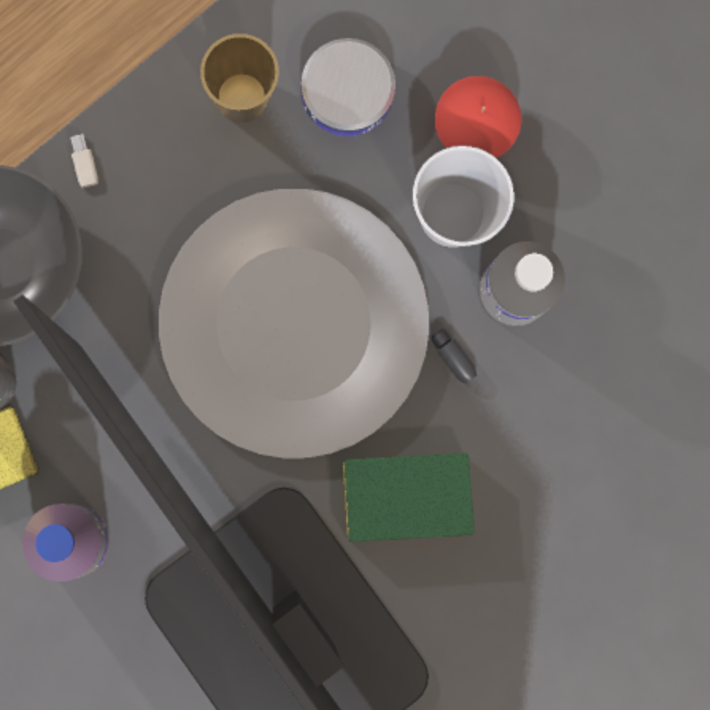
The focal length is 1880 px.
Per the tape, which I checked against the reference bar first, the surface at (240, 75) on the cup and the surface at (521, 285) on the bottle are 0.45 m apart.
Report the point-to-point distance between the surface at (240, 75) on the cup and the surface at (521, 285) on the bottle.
0.45 m

